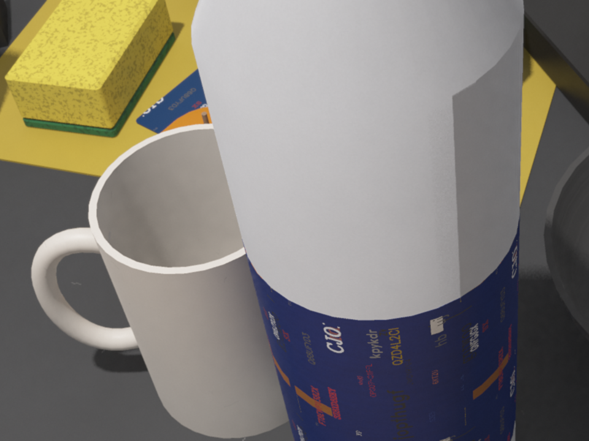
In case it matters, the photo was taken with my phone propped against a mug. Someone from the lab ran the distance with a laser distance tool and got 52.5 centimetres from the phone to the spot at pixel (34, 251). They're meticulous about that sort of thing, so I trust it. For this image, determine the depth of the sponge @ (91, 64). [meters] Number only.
0.56
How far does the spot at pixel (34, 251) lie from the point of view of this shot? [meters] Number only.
0.525
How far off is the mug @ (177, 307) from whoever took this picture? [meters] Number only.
0.376
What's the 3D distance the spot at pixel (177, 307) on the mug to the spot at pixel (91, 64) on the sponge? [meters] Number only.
0.224
